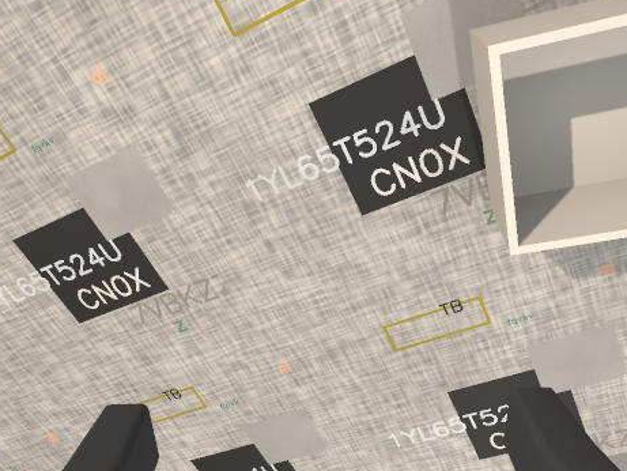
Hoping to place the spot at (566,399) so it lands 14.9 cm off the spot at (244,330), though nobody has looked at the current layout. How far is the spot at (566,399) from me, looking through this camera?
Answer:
29.6 cm.
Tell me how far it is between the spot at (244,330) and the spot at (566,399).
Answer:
19.2 cm.
